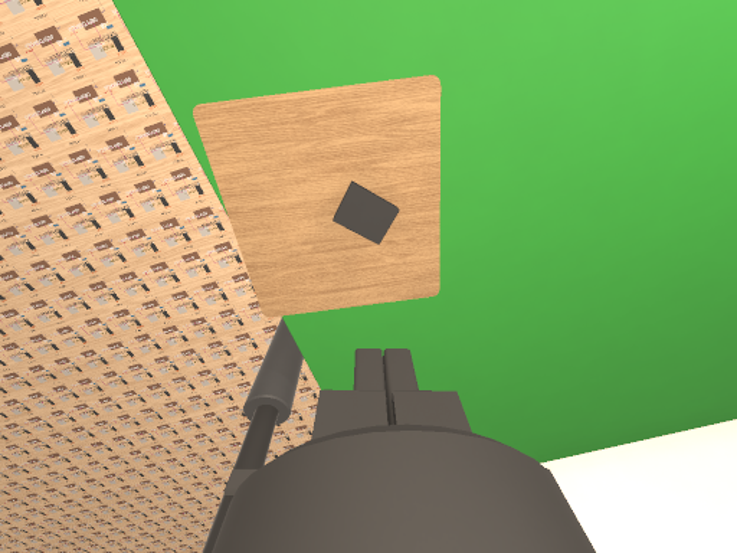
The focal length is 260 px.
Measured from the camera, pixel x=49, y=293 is 1315 mm away.
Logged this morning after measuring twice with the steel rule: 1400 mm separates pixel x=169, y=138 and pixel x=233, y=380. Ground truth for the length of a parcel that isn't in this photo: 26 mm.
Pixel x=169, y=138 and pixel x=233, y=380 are 1400 mm apart.
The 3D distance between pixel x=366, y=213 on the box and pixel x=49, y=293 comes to 1958 mm.
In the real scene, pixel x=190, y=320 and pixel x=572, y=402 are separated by 1726 mm, point to point.
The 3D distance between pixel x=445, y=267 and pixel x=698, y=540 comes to 763 mm.
